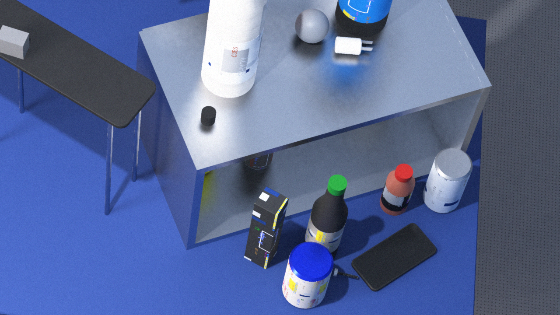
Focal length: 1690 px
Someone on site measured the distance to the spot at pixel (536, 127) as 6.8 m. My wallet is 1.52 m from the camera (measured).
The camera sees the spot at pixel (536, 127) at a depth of 6.8 m.
